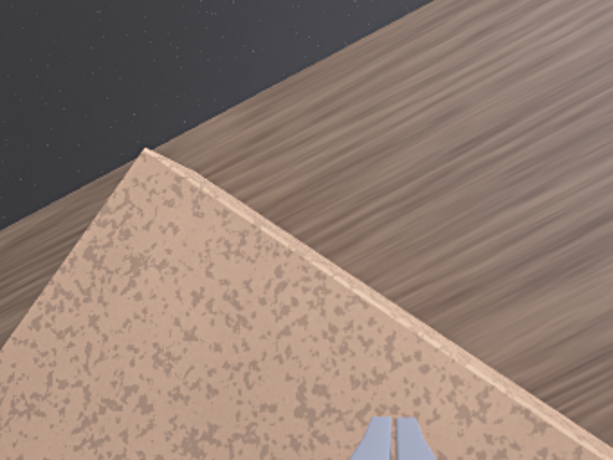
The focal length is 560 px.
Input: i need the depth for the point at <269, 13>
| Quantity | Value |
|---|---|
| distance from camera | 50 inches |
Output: 50 inches.
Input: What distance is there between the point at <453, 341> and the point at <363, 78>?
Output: 3.1 inches.
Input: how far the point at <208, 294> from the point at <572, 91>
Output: 4.3 inches.
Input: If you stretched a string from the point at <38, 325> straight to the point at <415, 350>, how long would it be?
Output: 3.7 inches.
